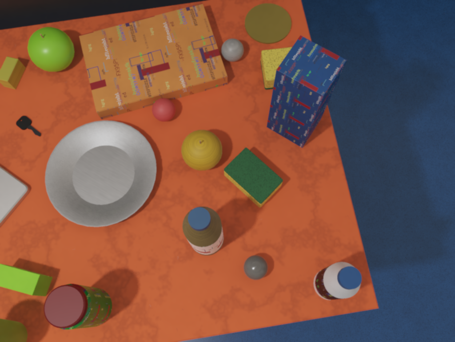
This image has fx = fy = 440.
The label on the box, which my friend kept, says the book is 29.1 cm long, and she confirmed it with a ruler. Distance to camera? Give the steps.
True size = 29.1 cm (your figure)
Opposite edges: (88, 77), (216, 43)
Apparent size = √((216 - 88)² + (77 - 43)²) = 132 px
Distance from the camera = focal length · true size / apparent size = 440 · 29.1 / 132 = 97.0 cm
